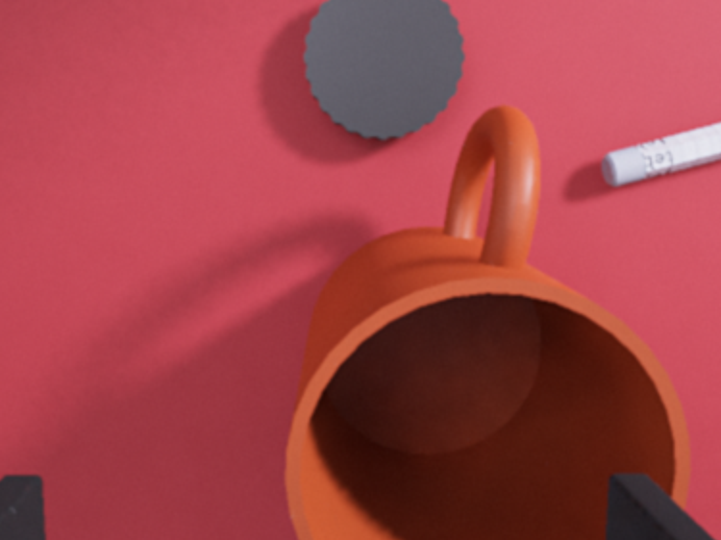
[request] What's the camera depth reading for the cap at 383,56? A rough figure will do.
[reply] Around 22 cm.
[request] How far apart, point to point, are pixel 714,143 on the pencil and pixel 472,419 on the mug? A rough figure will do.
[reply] Estimated: 12 cm.
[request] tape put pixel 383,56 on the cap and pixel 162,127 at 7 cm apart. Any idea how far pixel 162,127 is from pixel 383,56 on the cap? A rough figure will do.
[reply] No need to estimate: it's 7 cm.
